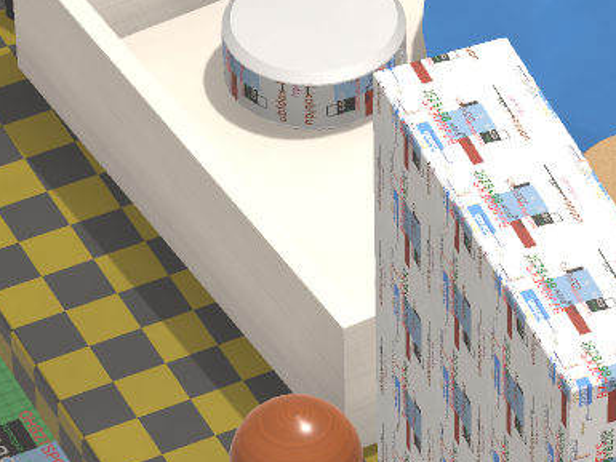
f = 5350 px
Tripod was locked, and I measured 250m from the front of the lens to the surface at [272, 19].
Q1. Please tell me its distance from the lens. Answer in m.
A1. 250m can't be right. It looks like about 2.45m.

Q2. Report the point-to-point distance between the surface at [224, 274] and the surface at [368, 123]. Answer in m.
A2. Straight line: 0.14m.

